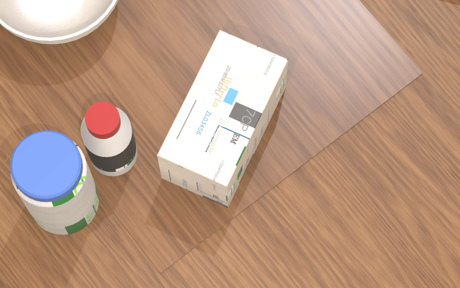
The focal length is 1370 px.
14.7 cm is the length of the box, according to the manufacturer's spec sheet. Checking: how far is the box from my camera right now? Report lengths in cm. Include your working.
Actual size = 14.7 cm (your figure)
Edge pixels: (188, 189), (257, 46)
Size in pixels = sqrt((257 - 188)^2 + (189 - 46)^2) = 159 px
Distance from the camera = focal length * actual size / size in pixels = 1370 * 14.7 / 159 = 126.7 cm
